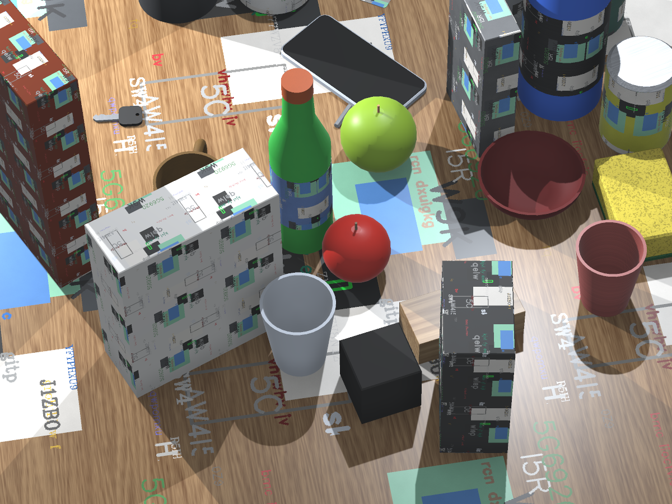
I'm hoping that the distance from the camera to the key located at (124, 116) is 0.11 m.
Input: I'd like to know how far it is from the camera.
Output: The camera sees the key located at (124, 116) at a depth of 2.48 m.
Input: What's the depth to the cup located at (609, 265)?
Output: The range from the camera to the cup located at (609, 265) is 2.34 m.
